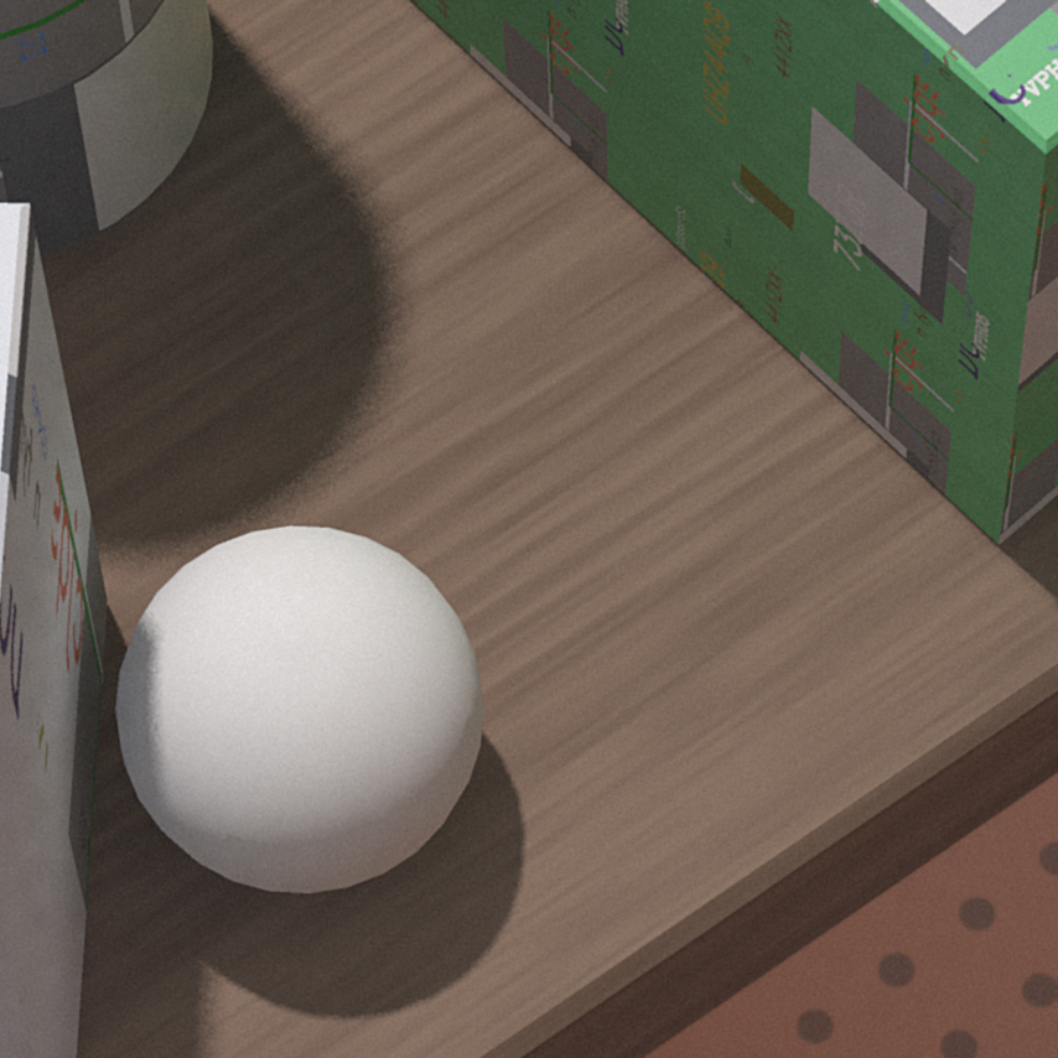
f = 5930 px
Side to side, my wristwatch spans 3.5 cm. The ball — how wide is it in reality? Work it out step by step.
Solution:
Depth ≈ 63.6 cm
Opposite edges: (121, 737), (479, 681)
Span in the image = √((479 − 121)² + (737 − 681)²) = 362 px
Real span = depth × span in the image / focal length = 63.6 × 362 / 5930 = 3.9 cm
